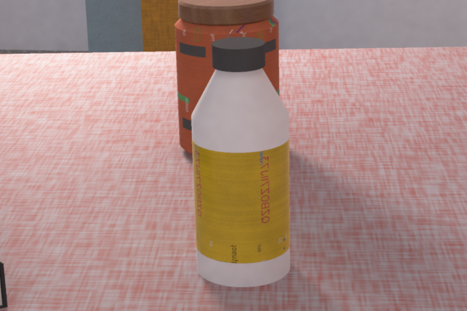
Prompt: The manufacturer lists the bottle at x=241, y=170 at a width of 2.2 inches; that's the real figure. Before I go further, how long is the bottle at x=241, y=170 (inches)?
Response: 5.8 inches

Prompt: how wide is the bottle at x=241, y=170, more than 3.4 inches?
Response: no

